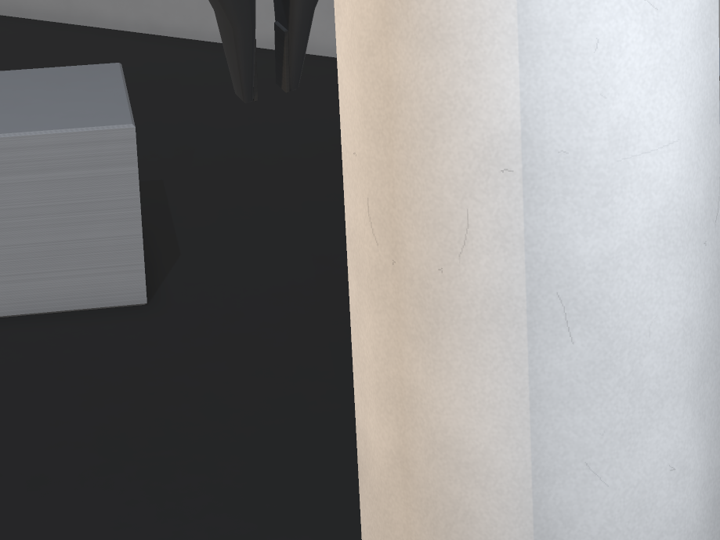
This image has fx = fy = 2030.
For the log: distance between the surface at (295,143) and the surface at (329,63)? The Euclidean distance from the surface at (295,143) to the surface at (329,63) measures 0.481 m.
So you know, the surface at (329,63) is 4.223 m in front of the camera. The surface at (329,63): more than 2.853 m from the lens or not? yes
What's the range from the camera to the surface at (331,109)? The camera is separated from the surface at (331,109) by 3.958 m.
